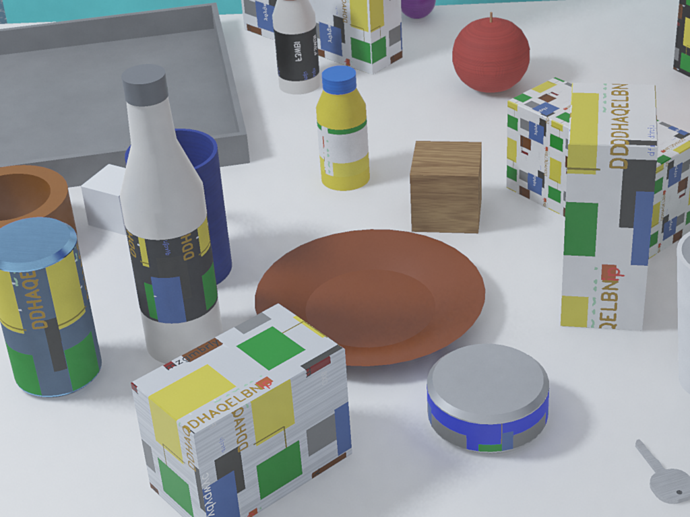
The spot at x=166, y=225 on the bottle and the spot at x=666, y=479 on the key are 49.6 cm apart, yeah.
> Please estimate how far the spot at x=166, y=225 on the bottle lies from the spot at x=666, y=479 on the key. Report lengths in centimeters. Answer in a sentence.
The direct distance between the spot at x=166, y=225 on the bottle and the spot at x=666, y=479 on the key works out to 49.6 cm.
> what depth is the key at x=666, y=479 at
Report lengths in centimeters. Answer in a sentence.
The key at x=666, y=479 sits 116 cm from the camera.
